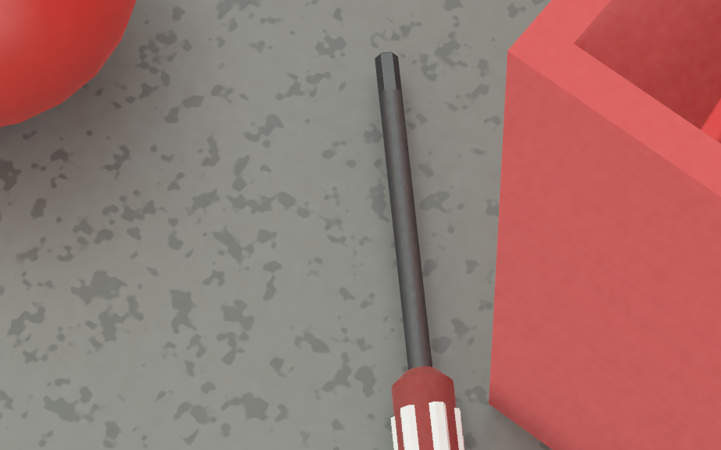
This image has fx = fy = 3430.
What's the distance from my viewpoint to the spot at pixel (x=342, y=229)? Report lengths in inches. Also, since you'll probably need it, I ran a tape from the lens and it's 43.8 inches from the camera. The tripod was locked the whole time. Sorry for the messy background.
43.8 inches
